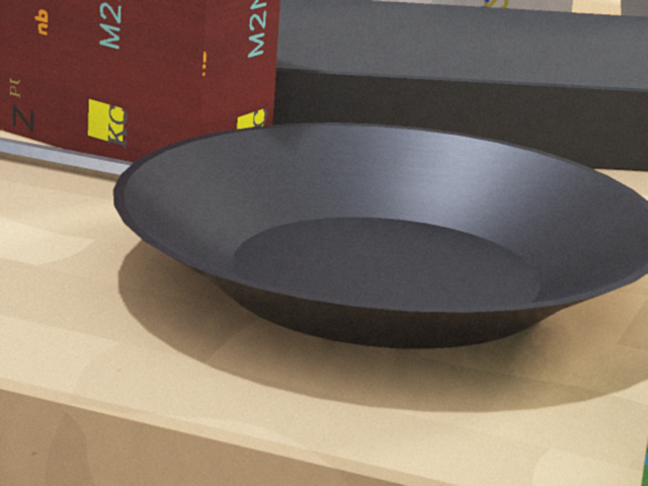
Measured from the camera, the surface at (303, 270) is 21.2 inches away.
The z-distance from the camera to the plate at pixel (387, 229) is 22.6 inches.
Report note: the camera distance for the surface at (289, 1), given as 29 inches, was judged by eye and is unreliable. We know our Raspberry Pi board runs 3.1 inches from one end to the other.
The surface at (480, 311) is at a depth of 18.5 inches.
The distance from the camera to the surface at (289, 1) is 28.8 inches.
